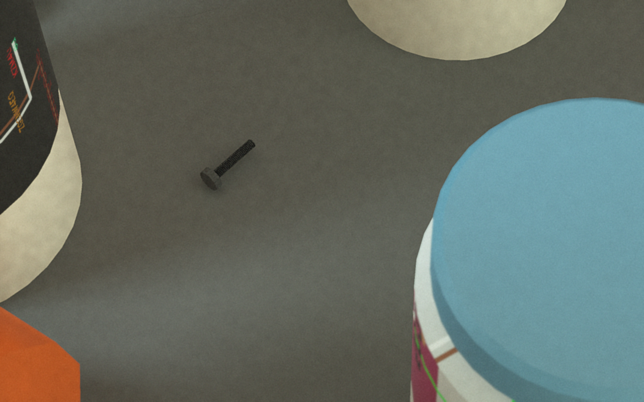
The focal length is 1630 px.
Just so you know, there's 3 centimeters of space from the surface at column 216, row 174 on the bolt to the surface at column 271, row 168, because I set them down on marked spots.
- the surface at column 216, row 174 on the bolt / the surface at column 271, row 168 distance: 3 centimeters
